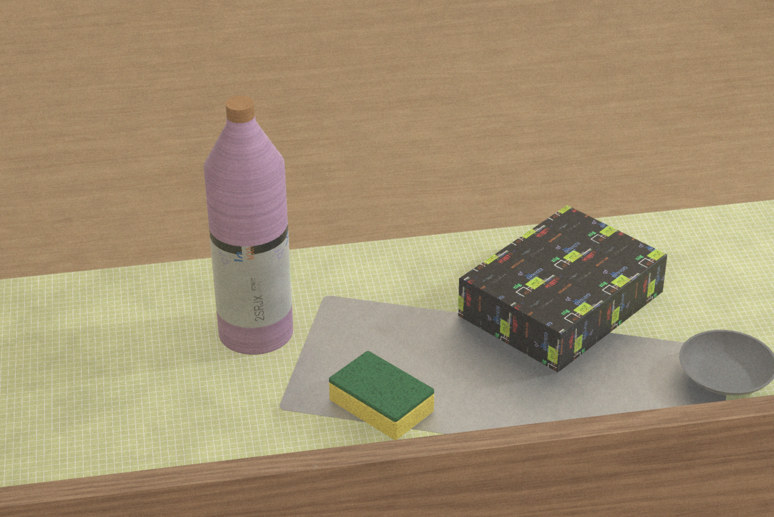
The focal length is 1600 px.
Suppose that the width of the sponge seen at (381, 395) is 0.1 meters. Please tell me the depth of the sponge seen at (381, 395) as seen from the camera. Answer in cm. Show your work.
Real span = 10.0 cm (your figure)
Endpoints: (364, 421), (397, 368)
Span in the image = √((397 - 364)² + (421 - 368)²) = 62 px
Distance = focal length · real span / span in the image = 1600 · 10.0 / 62 = 258.1 cm
